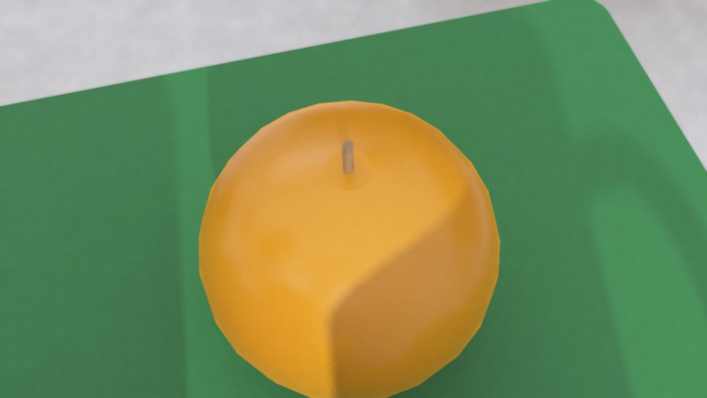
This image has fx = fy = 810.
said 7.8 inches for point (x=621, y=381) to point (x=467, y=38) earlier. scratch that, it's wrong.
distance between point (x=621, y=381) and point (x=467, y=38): 5.8 inches.
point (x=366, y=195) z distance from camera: 7.6 inches.
